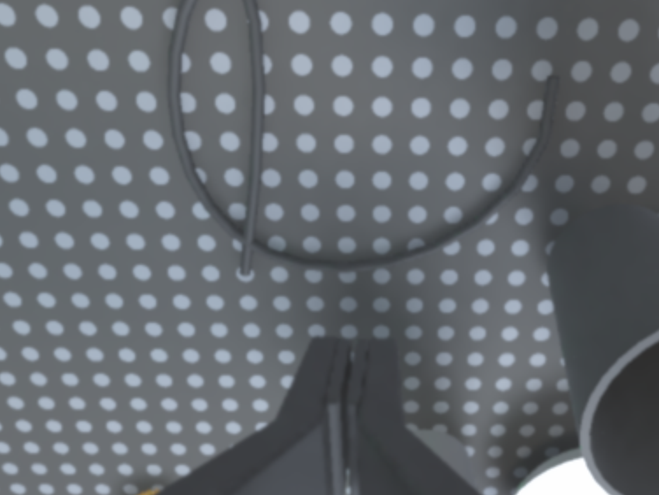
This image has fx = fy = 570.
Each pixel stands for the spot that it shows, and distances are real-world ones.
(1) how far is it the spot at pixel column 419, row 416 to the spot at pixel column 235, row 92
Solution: About 19.5 centimetres.
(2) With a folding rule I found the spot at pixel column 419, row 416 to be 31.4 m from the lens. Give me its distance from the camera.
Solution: About 31.4 centimetres, going by the photo. Is 31.4 m a typo?
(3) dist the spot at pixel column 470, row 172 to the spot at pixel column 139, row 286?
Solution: About 16.9 centimetres.
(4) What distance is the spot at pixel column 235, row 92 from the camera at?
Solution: About 24.4 centimetres.
